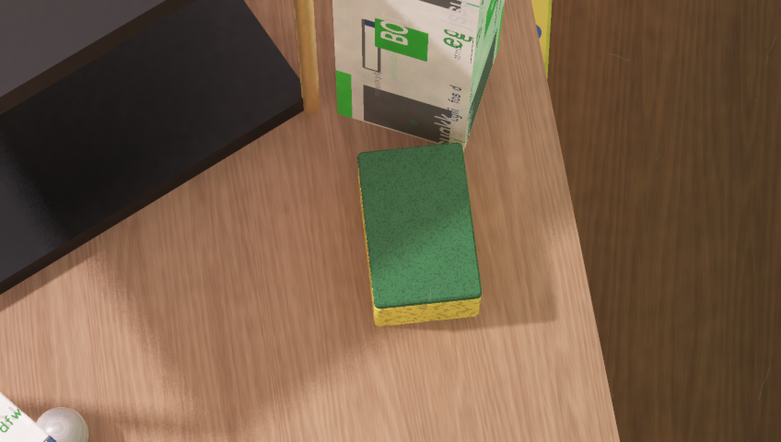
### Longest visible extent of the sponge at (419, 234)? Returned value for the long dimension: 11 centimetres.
11 centimetres.

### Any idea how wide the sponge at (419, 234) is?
6.8 centimetres

